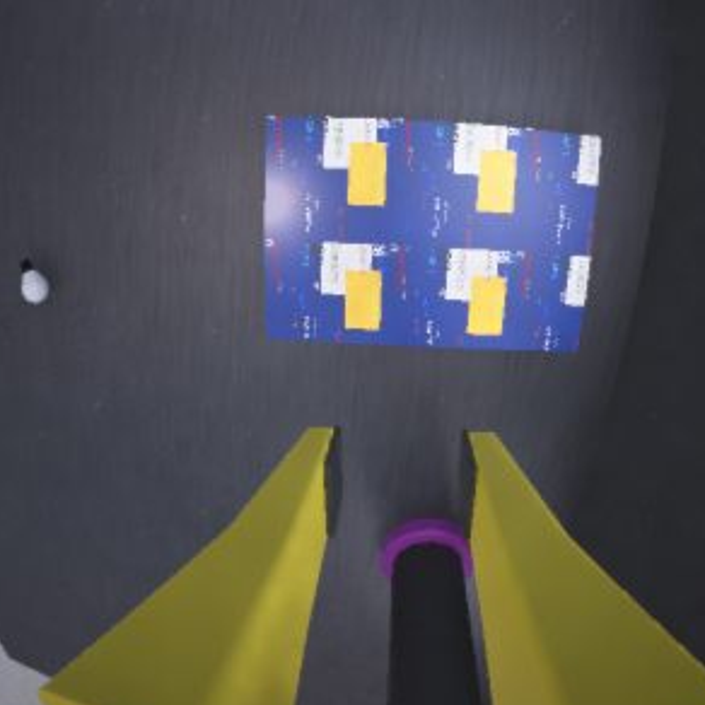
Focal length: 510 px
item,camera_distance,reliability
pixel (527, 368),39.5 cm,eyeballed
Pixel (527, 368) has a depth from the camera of 39.4 cm.
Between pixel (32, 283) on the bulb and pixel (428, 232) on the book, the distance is 34.2 cm.
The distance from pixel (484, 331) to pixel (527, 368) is 6.7 cm.
